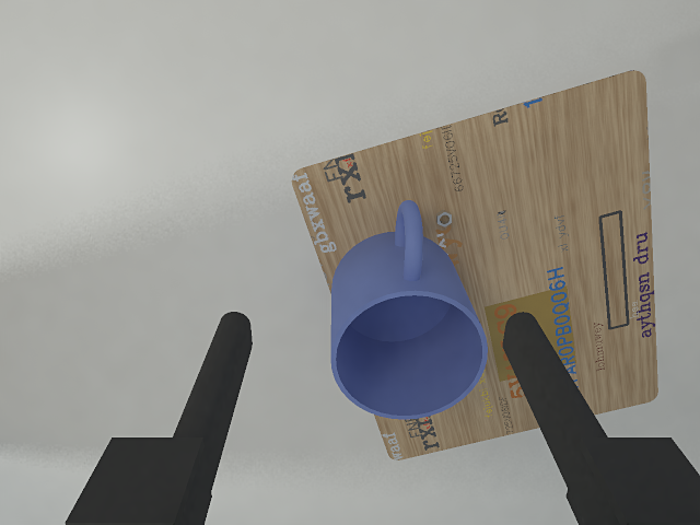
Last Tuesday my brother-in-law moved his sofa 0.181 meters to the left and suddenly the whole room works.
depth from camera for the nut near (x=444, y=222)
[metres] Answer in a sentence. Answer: It's about 0.355 meters away.
